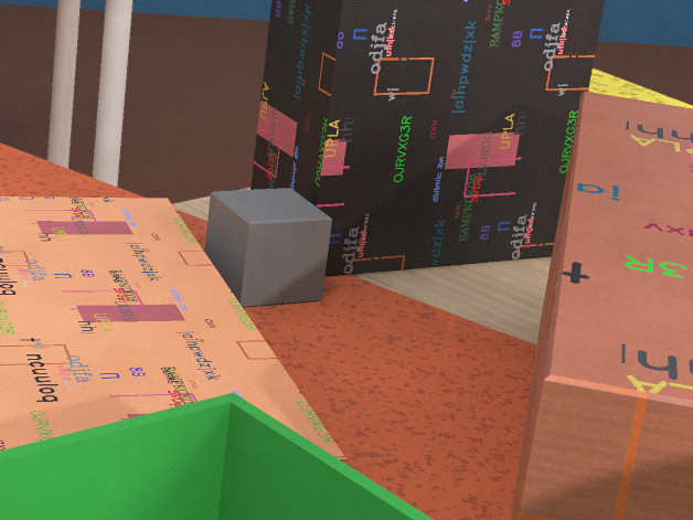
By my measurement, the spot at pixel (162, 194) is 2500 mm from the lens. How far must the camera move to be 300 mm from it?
Going by the figure you gave, it's 2200 mm.

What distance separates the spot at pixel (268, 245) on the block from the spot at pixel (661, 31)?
3647 mm

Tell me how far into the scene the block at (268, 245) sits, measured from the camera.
That's 434 mm.

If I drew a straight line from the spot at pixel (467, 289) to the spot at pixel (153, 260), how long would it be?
95 mm

